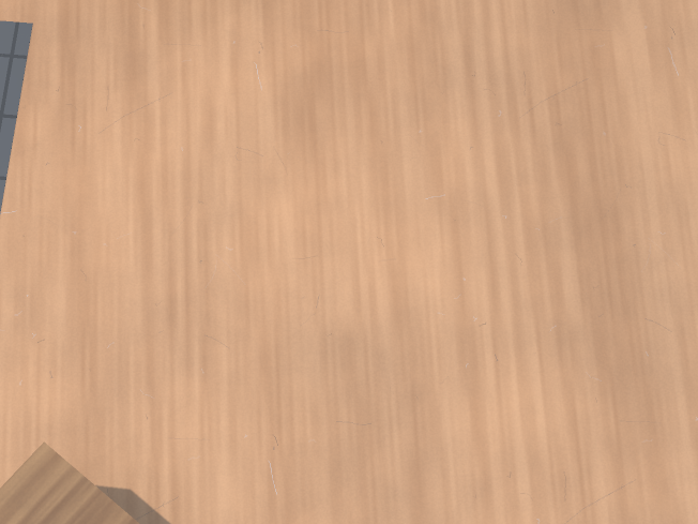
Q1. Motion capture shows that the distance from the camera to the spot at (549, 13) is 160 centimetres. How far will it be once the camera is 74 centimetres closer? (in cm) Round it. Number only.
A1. 86

